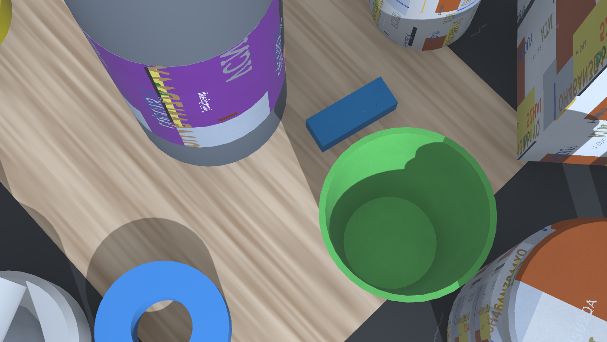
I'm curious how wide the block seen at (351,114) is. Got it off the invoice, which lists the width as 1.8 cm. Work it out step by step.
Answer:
Physical span = 1.8 cm (given)
No estimate is needed, so the answer is 1.8 cm.
